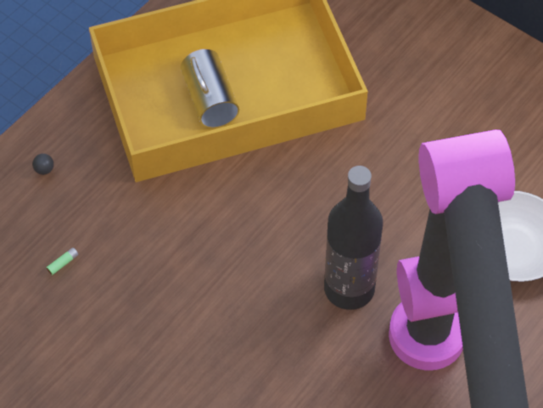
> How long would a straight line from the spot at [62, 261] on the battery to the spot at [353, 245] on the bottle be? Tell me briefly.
Roughly 0.46 m.
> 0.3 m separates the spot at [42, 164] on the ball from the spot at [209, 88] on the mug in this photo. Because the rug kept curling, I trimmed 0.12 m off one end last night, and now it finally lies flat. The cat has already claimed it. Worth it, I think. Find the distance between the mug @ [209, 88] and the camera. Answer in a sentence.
The depth is 2.32 m.
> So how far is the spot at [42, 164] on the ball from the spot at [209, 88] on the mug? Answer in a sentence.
It's 0.3 m.
